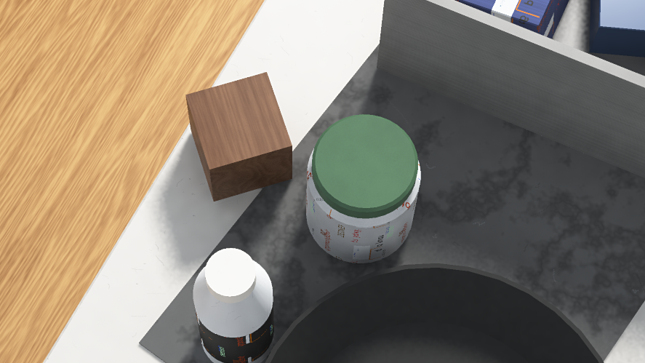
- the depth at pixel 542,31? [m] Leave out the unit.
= 1.049
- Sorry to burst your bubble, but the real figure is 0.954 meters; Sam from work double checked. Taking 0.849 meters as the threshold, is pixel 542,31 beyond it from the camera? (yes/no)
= yes
